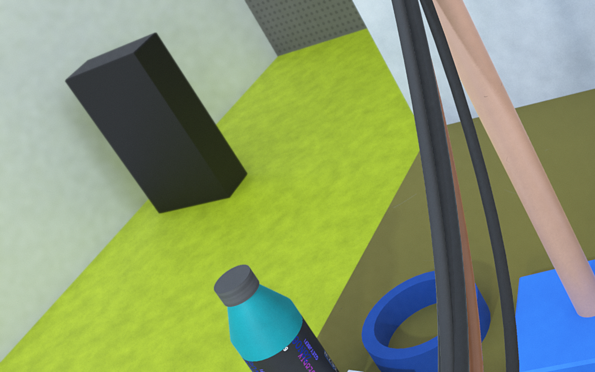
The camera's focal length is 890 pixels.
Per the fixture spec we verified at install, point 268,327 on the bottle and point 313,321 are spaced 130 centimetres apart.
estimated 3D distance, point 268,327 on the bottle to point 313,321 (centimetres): 130
